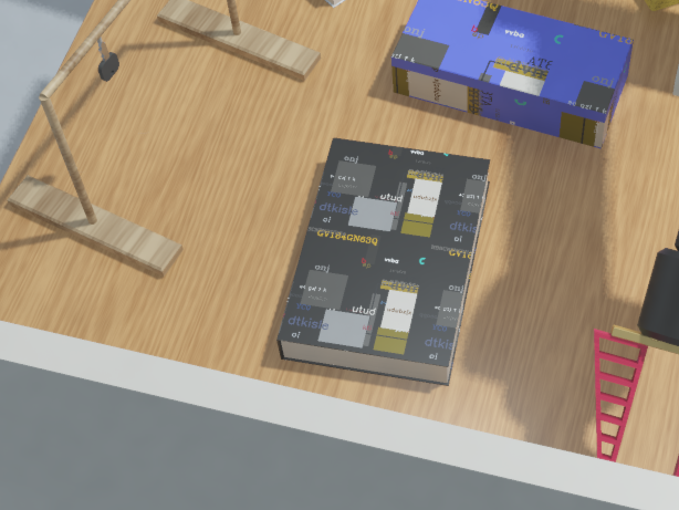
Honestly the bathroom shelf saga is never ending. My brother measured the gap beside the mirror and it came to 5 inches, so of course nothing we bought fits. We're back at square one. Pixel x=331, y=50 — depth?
52.2 inches.

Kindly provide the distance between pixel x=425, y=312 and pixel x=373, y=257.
2.6 inches.

